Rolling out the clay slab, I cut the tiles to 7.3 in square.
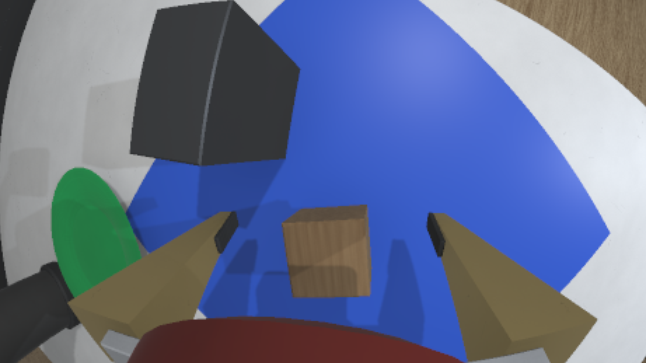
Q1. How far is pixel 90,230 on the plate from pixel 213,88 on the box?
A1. Around 10.2 in.

